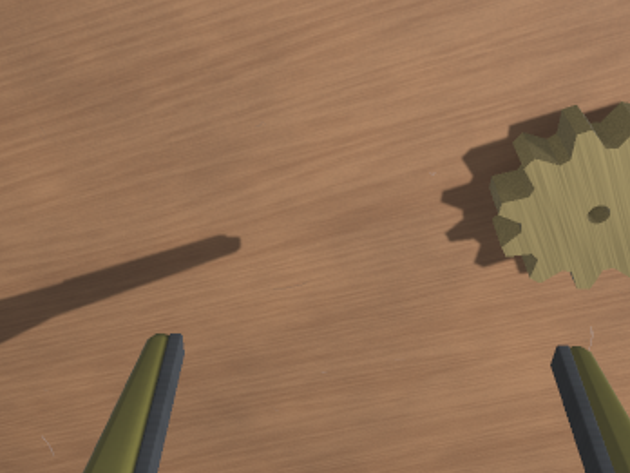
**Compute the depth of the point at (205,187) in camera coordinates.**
19.2cm

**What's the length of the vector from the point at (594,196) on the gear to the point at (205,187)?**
10cm

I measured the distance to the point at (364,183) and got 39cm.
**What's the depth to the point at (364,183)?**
39cm

